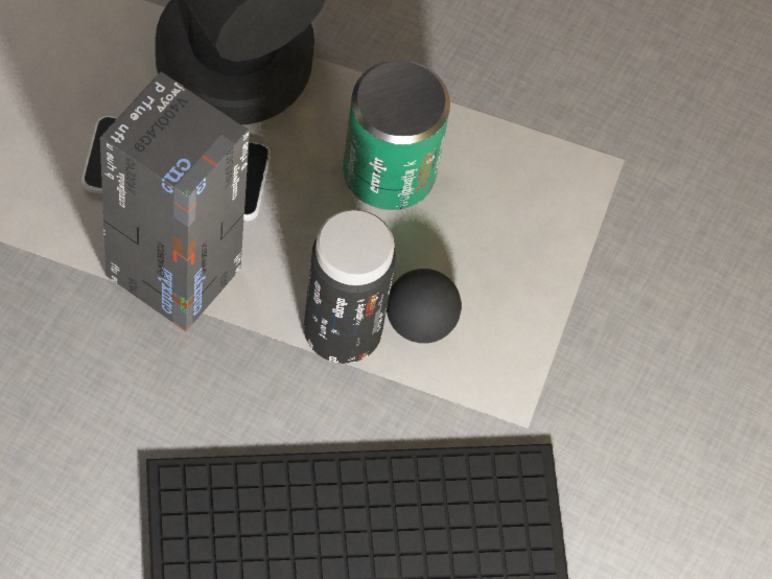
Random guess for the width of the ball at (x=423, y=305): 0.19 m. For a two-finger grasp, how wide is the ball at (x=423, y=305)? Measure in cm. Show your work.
Distance: about 185.9 cm
Endpoints: (389, 299), (460, 312)
Span in the image = sqrt((460 - 389)^2 + (312 - 299)^2) = 72 px
Focal length: about 2490 px
Physical span = distance * span in the image / focal length = 185.9 * 72 / 2490 = 5.4 cm
